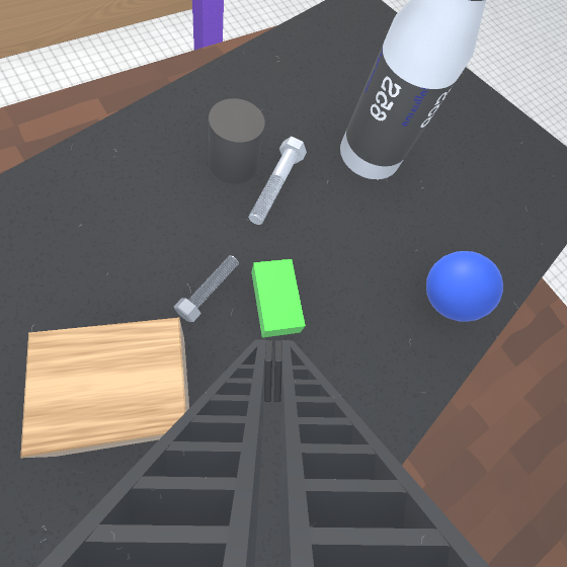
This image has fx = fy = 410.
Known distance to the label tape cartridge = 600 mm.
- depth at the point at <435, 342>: 254 mm
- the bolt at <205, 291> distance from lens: 232 mm
